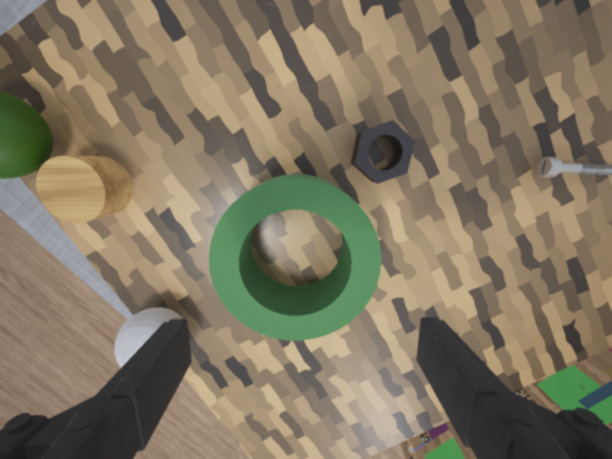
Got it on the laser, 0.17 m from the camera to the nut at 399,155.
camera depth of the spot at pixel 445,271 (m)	0.201
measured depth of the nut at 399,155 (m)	0.17
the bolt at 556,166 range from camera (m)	0.172
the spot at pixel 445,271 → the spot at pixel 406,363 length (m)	0.079
